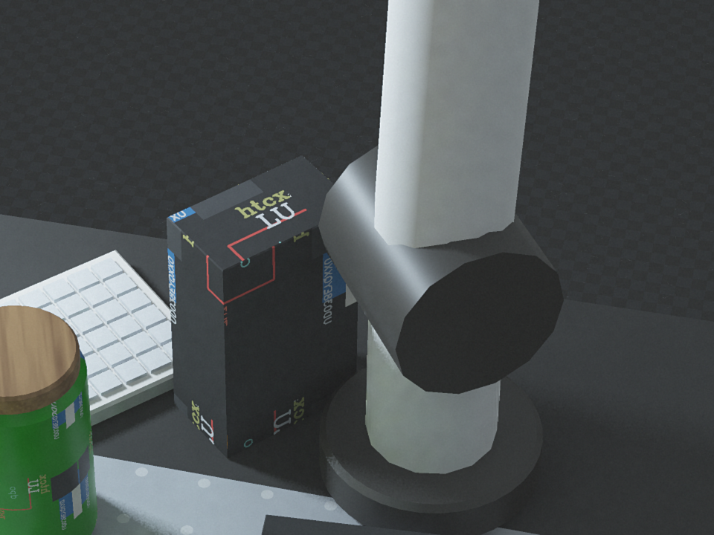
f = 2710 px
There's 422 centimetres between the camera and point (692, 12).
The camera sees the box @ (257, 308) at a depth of 195 centimetres.
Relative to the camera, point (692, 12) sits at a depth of 422 centimetres.
